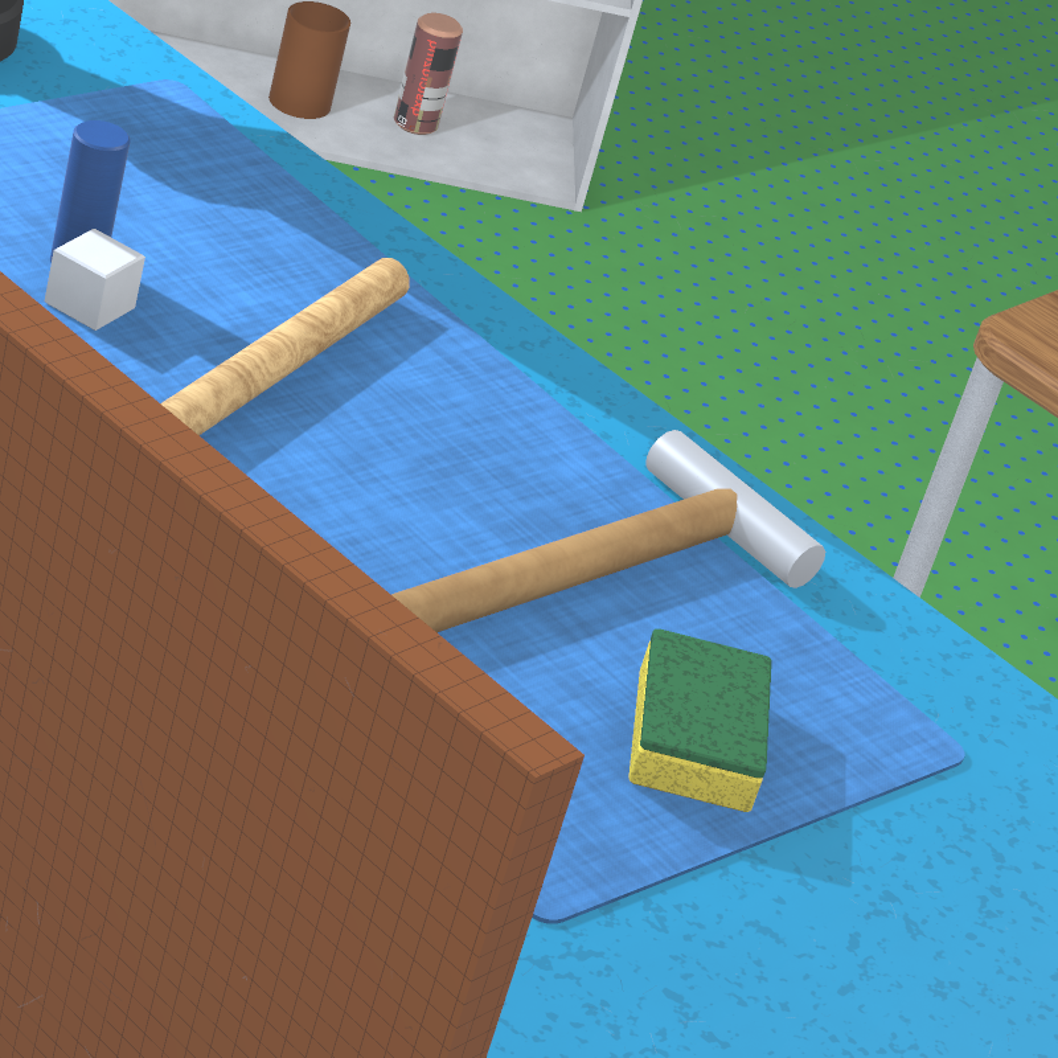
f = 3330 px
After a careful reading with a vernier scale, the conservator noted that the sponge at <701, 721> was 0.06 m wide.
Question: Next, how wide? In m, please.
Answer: 0.06 m

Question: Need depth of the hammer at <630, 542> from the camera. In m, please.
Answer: around 1.6 m

